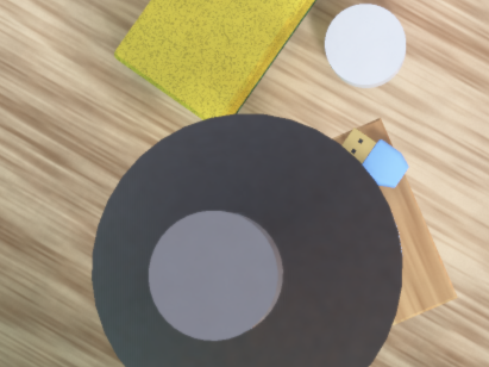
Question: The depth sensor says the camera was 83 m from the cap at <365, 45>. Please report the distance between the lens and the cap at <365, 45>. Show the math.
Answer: 83 m can't be right, so I'll go by the picture.
Real span: about 4.3 cm
Edges: (325, 45), (405, 45)
Span in pixels = 405 - 325 = 80 px
Focal length: about 1550 px
Distance = focal length * real span / span in pixels = 1550 * 4.3 / 80 = 83.3 cm
